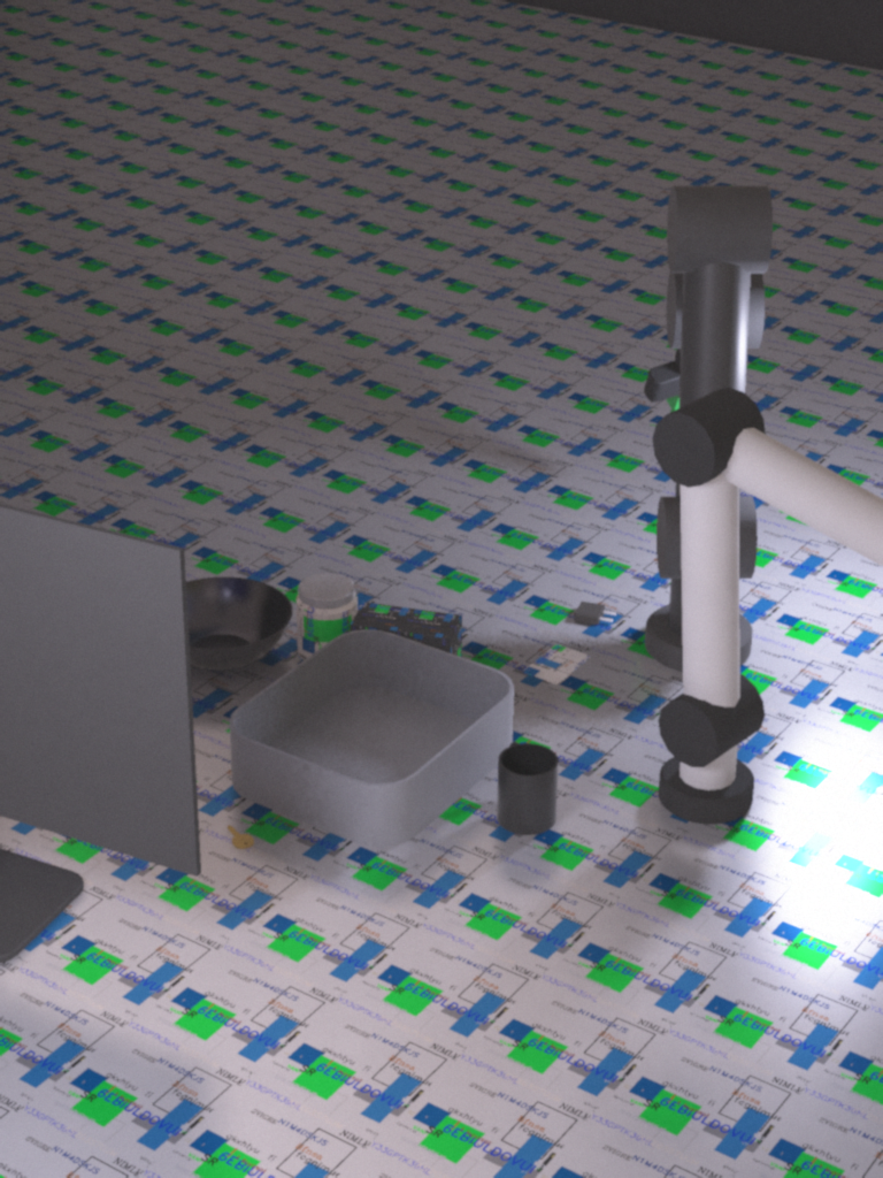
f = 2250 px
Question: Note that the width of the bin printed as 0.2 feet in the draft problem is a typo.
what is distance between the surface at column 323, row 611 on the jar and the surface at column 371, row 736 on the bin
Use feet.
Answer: Close to 0.6 feet.

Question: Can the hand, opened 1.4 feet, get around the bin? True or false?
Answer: True

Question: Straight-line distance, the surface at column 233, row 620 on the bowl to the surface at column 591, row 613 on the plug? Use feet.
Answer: Just about 1.6 feet.

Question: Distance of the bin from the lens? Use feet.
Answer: About 9.1 feet from the camera.

